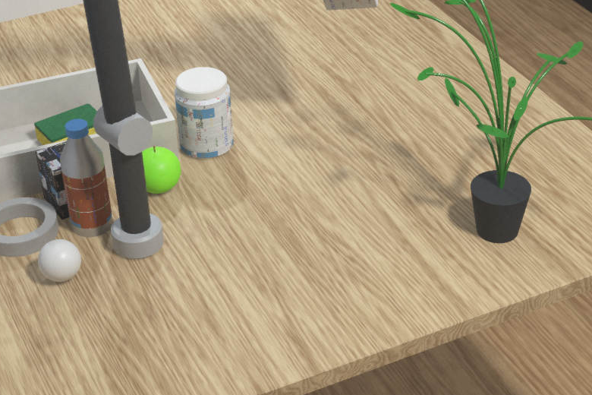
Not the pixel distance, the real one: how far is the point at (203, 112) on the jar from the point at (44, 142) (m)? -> Approx. 0.27 m.
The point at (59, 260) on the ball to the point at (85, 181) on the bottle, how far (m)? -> Approx. 0.12 m.
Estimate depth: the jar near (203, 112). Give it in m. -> Approx. 1.84 m.
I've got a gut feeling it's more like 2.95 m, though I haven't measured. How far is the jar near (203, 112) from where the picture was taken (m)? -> Approx. 1.84 m.
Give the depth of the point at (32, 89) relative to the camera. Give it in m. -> Approx. 1.95 m.
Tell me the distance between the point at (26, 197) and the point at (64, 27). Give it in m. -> Approx. 0.56 m.
